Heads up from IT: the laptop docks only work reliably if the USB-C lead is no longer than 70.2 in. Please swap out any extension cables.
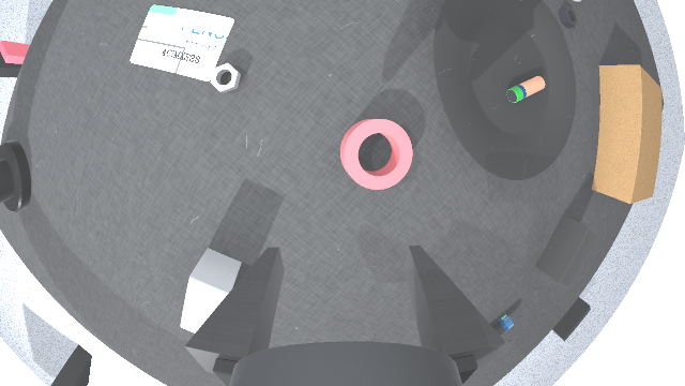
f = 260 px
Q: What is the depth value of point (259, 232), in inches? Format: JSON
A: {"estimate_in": 8.3}
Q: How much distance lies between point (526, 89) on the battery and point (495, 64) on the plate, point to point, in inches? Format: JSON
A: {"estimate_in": 1.5}
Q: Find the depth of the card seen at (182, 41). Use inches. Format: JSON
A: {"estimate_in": 6.2}
